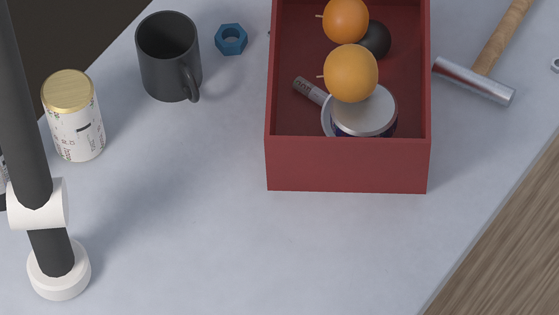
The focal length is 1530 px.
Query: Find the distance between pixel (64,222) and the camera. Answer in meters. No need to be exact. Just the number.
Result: 1.7
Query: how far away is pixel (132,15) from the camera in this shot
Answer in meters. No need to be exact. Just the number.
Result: 2.7
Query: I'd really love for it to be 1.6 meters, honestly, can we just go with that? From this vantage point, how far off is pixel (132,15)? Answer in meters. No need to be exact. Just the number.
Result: 2.7
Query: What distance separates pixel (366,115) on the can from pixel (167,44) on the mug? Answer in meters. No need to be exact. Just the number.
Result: 0.3
